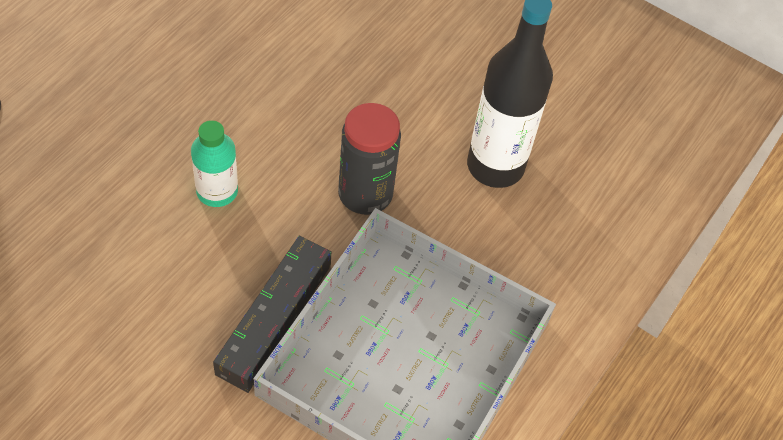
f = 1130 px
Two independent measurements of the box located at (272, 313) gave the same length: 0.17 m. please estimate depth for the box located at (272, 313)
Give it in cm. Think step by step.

Real size = 17.0 cm (as stated)
Opposite edges: (227, 381), (316, 244)
Size in pixels = √((316 − 227)² + (381 − 244)²) = 163 px
Depth = focal length × real size / size in pixels = 1130 × 17.0 / 163 = 117.9 cm
